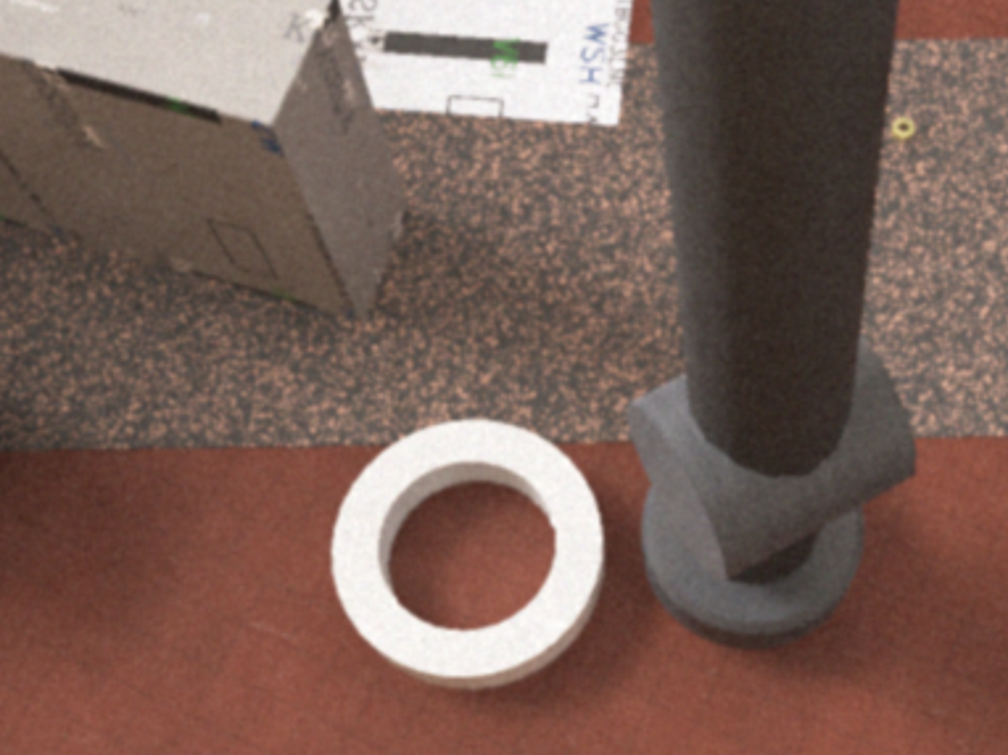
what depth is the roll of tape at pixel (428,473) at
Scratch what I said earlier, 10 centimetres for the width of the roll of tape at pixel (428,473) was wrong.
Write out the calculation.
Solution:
True size ≈ 11.2 cm
Endpoints: (350, 614), (590, 494)
Size in pixels = √((590 - 350)² + (614 - 494)²) = 268 px
Focal length ≈ 1330 px
Depth = focal length · true size / size in pixels = 1330 · 11.2 / 268 = 55.6 cm
